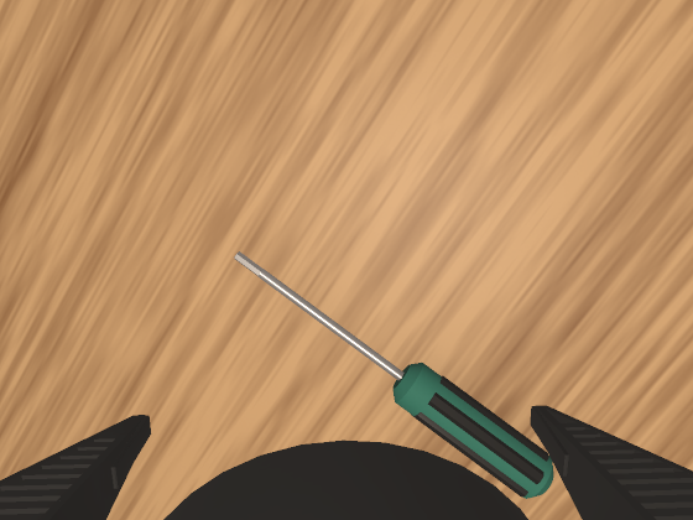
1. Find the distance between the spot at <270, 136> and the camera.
6.8 inches.
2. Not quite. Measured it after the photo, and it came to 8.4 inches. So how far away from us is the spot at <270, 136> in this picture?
8.4 inches.
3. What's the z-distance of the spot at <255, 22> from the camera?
8.1 inches.
